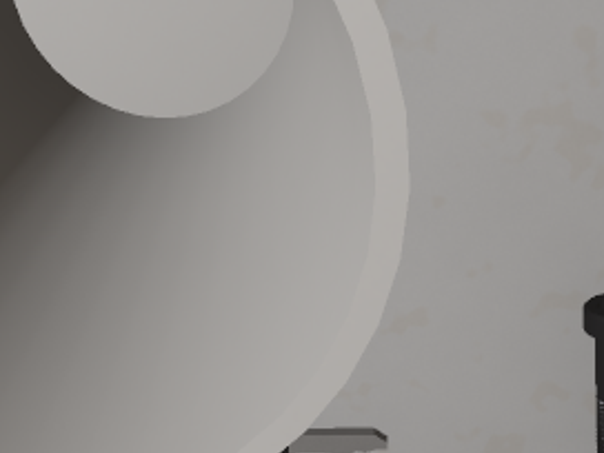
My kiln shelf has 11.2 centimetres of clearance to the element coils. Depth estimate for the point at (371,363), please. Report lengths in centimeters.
21.6
